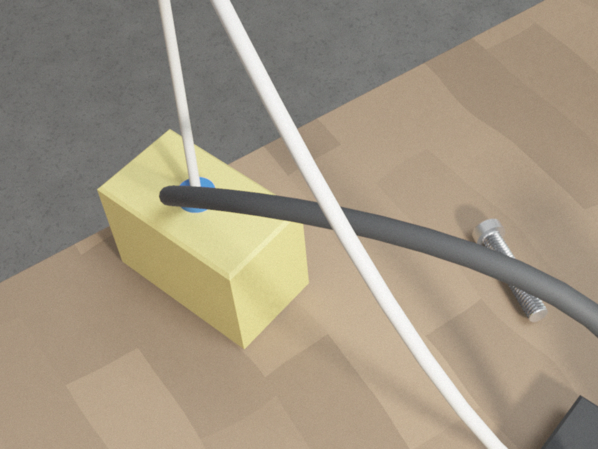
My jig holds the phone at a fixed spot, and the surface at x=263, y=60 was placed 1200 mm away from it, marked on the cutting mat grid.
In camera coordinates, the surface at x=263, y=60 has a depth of 1200 mm.
